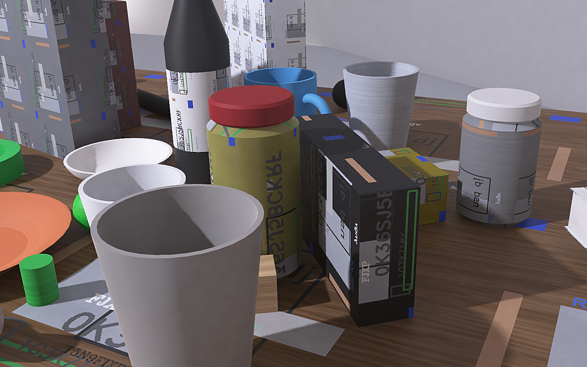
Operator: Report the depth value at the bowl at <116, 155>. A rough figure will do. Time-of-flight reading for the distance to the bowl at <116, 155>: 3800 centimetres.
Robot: It looks closer to 68 centimetres, so I'd double-check that 3800 centimetres.
